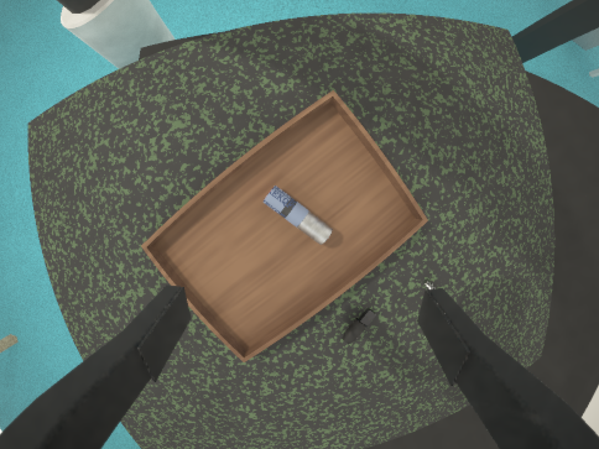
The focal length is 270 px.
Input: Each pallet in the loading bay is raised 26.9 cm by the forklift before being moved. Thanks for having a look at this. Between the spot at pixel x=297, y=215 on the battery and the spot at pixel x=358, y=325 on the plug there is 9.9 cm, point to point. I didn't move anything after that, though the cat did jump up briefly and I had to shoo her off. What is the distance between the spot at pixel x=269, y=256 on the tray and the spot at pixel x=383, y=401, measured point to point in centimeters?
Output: Around 19 centimeters.
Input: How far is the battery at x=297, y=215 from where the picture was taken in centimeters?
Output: Around 17.5 centimeters.
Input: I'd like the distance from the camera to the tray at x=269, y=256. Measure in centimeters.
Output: Around 19.1 centimeters.
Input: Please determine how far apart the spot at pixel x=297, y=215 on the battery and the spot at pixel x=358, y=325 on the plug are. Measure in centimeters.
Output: 9.9 centimeters.
